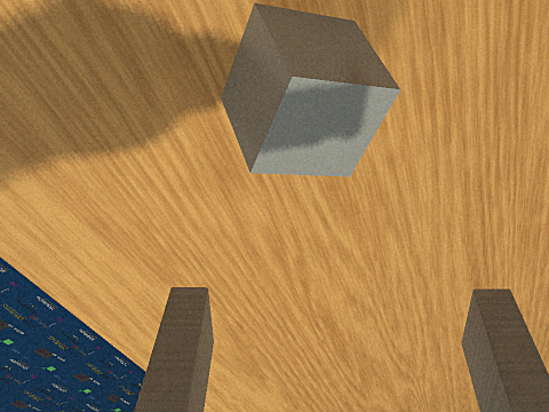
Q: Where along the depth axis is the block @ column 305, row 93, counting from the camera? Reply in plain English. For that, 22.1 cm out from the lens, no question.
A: That's 22.1 cm.
